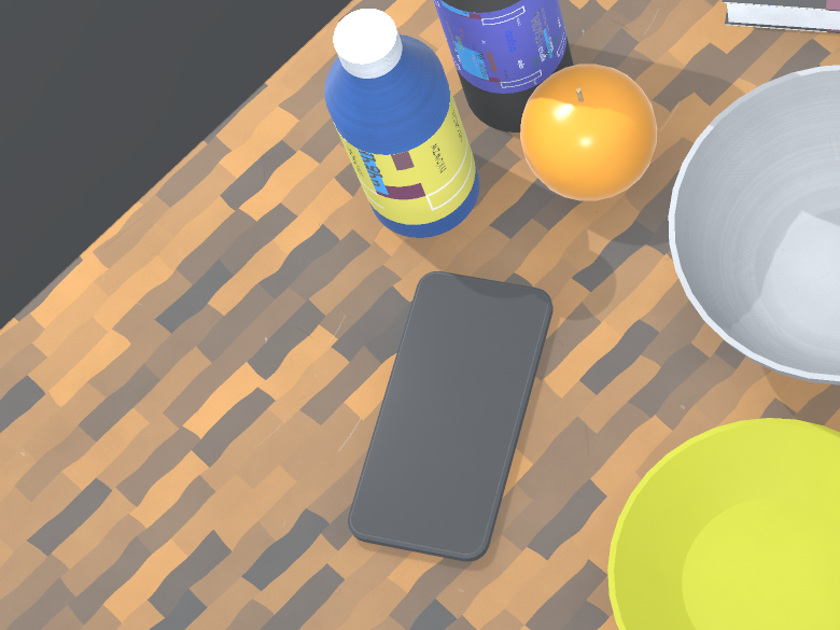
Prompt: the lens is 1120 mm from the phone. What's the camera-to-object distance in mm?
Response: 1120

